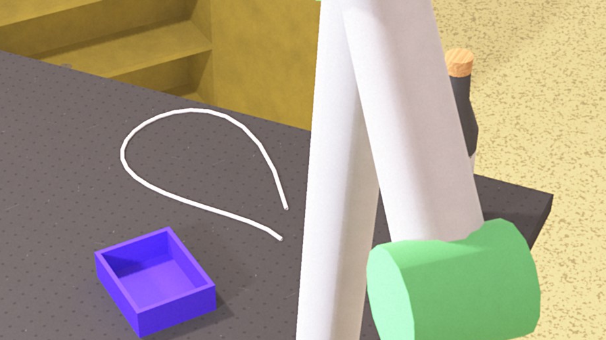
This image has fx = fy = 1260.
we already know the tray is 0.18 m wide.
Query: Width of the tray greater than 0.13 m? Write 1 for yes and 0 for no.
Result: 1
